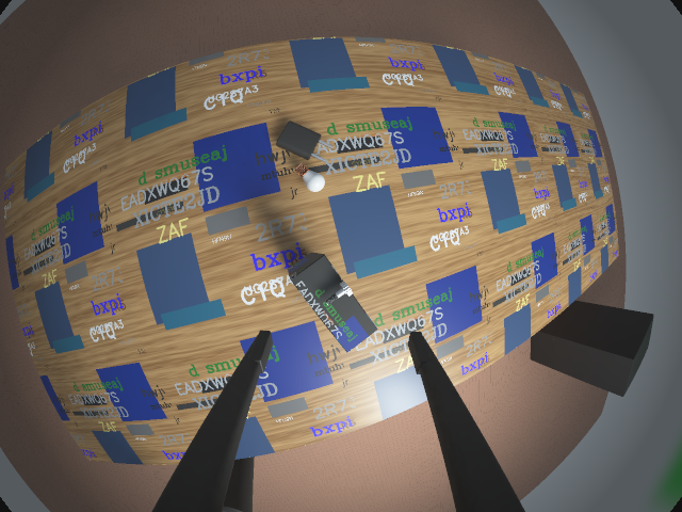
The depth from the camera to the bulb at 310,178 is 26.3 centimetres.
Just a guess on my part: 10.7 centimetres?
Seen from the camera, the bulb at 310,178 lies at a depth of 26.3 centimetres.
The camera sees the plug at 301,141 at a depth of 26.4 centimetres.
